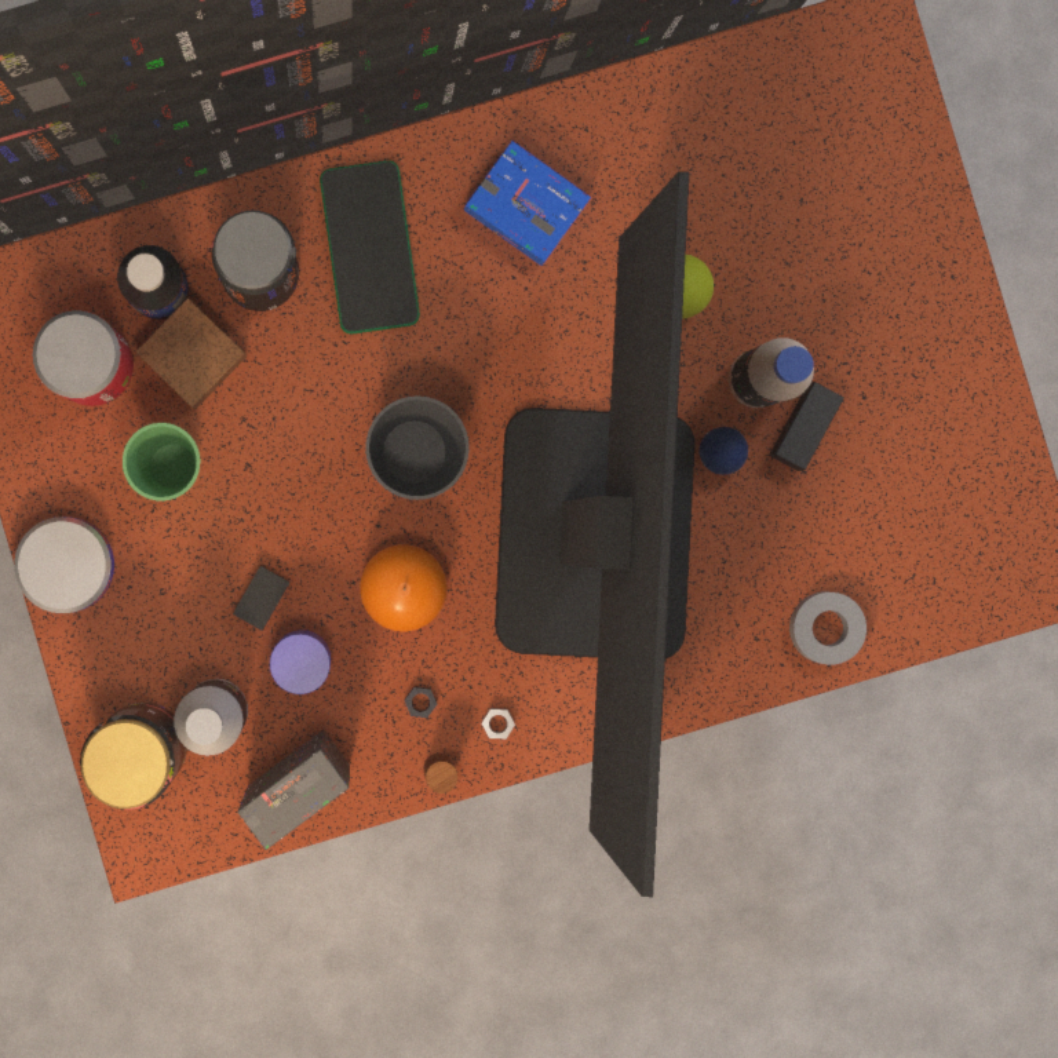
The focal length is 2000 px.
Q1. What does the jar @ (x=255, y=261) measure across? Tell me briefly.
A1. About 0.2 ft across.

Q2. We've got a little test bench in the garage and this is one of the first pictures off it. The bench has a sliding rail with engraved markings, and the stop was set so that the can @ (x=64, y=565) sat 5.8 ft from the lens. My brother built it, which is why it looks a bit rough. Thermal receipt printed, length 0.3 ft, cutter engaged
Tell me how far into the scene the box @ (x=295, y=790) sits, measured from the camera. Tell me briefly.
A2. 5.4 ft from the camera.

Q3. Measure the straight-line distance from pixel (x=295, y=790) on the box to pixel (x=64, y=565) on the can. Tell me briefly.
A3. It comes to 1 ft.

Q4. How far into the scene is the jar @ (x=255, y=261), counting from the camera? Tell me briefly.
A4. That's 5.4 ft.

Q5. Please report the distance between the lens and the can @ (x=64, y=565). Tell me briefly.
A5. The camera is 5.8 ft from the can @ (x=64, y=565).

